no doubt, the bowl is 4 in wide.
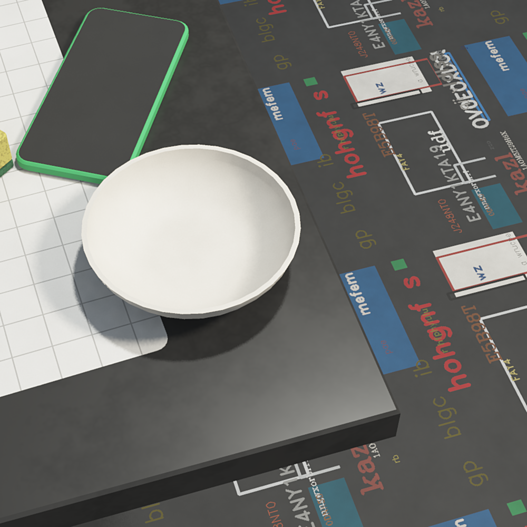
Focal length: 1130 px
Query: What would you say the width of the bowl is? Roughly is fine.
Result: 4 in
